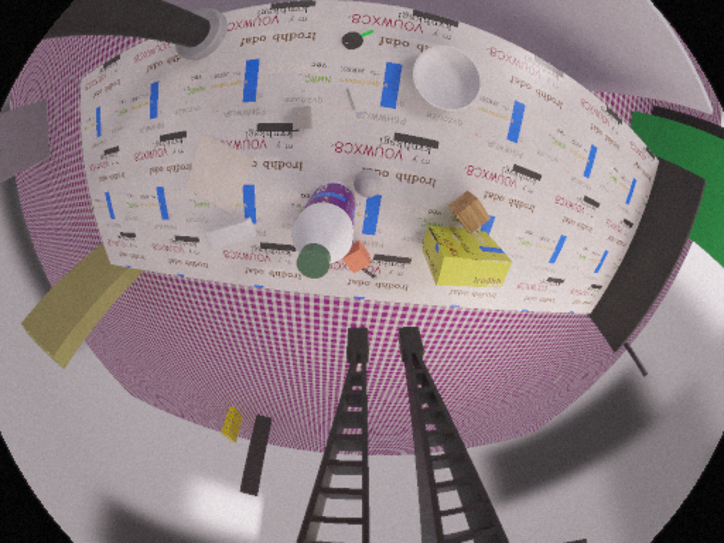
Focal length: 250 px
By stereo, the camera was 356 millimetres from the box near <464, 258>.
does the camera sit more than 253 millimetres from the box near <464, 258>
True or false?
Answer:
true
